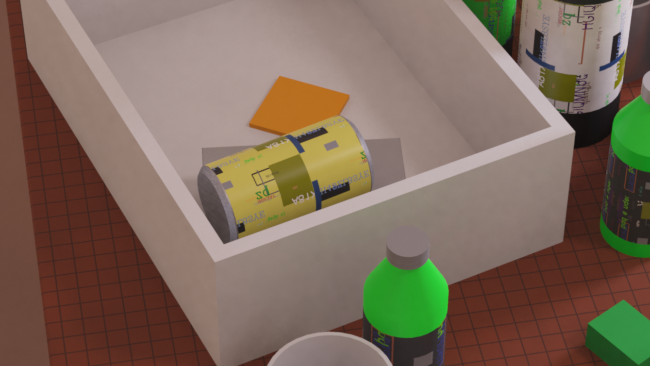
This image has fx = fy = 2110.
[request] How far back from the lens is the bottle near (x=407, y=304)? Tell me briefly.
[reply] Estimated at 4.8 feet.
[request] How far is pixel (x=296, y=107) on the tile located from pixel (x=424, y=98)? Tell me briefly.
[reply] Estimated: 0.4 feet.
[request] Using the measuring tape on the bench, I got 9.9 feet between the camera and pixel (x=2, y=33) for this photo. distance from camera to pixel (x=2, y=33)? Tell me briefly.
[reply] That's given as 9.9 feet.
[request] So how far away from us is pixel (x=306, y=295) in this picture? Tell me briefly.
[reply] 5.1 feet from the camera.
